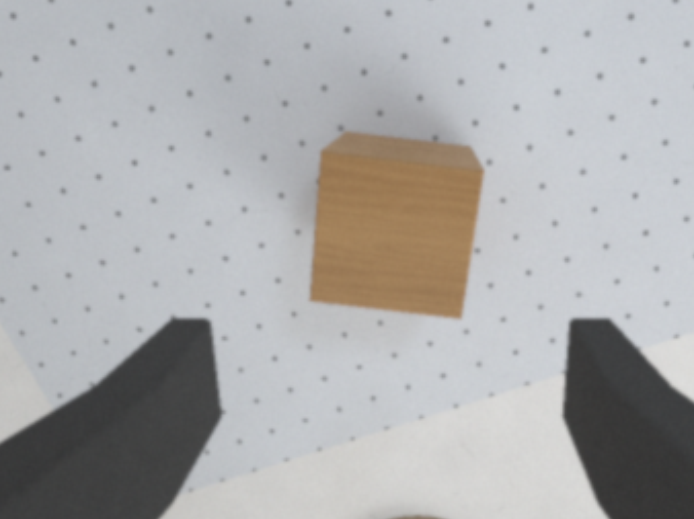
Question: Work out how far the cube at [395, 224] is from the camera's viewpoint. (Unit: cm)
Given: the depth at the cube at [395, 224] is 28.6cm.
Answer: 28.6 centimeters

